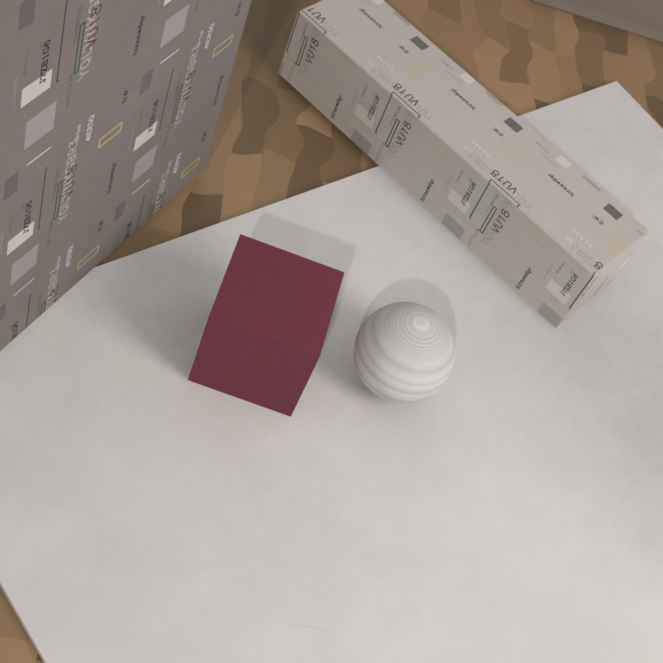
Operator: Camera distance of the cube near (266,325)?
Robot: 448 mm.
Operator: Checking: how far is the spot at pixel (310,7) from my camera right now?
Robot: 571 mm.
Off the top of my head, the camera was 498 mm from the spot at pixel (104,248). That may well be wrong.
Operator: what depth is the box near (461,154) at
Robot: 540 mm.
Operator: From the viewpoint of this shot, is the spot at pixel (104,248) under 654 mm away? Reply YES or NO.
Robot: YES.
